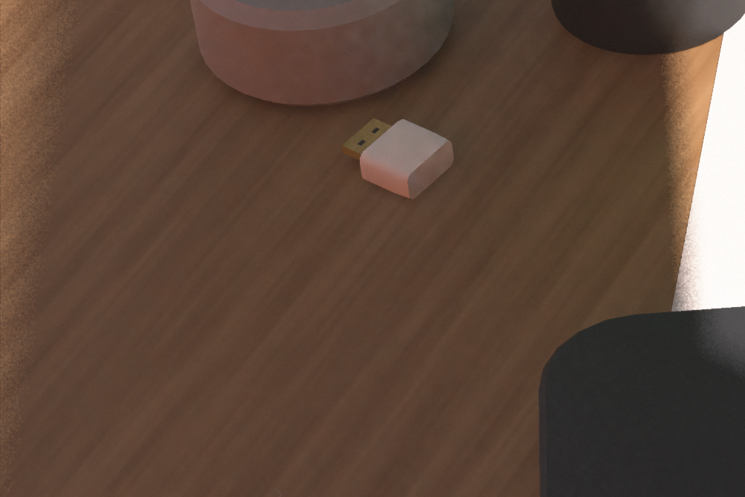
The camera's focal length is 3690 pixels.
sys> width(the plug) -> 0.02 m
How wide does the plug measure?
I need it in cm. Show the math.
Actual size = 2.0 cm (your figure)
So the width is 2.0 cm.
